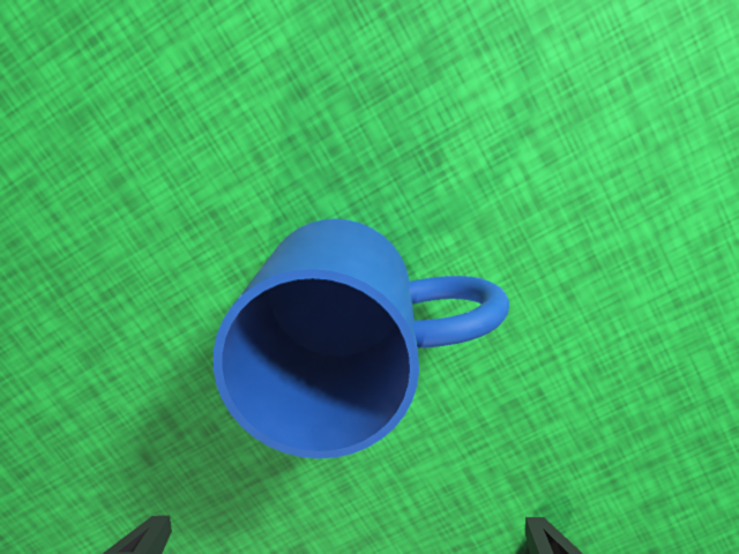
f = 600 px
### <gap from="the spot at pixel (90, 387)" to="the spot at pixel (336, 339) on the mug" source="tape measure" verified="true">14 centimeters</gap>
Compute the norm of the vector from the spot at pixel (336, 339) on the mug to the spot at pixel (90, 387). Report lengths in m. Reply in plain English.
The 3D distance between the spot at pixel (336, 339) on the mug and the spot at pixel (90, 387) comes to 0.14 m.

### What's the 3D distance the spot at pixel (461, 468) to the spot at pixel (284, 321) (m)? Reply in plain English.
Taking depth into account, the spot at pixel (461, 468) and the spot at pixel (284, 321) are 0.13 m apart.

